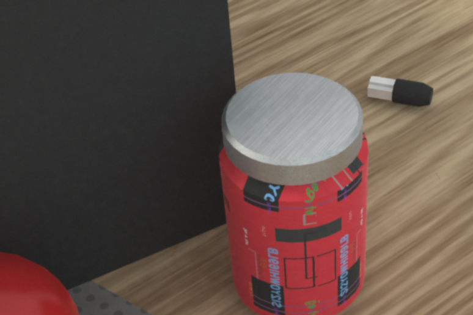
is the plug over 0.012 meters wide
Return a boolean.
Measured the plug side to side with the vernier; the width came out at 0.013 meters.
true

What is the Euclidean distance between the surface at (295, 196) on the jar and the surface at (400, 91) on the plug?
Straight line: 0.184 meters.

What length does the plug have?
It's 0.037 meters long.

